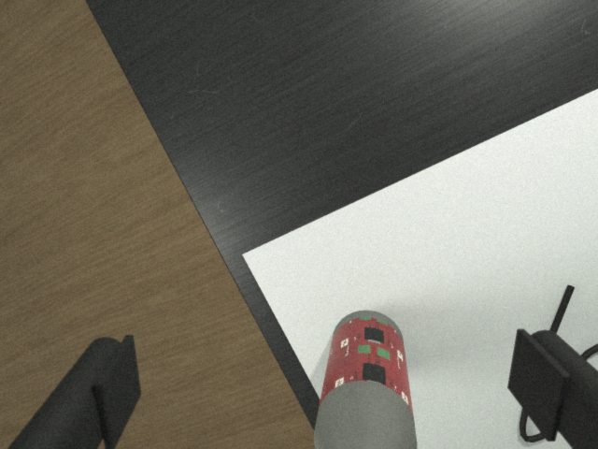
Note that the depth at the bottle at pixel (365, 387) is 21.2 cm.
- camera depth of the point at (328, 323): 30.6 cm
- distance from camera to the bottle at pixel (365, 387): 21.2 cm
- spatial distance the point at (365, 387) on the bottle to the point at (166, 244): 94.4 cm
